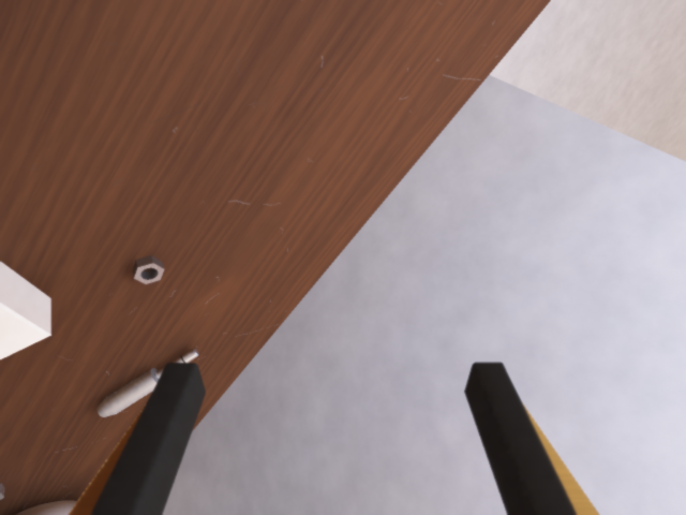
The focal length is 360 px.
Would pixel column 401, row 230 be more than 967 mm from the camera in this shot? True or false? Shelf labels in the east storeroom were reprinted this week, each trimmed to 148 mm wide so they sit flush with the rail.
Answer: false
